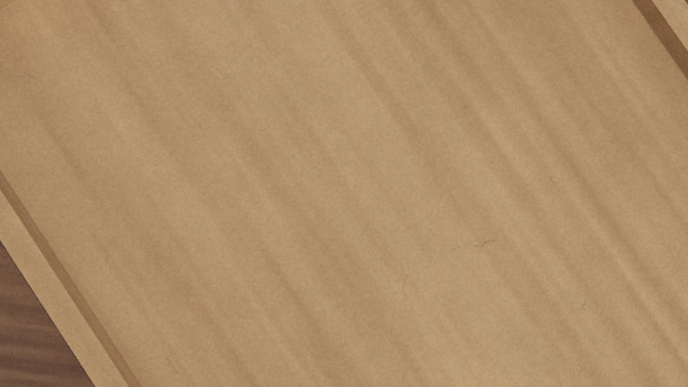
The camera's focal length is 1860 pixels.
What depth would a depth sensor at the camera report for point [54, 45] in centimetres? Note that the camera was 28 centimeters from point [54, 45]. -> 28 centimeters
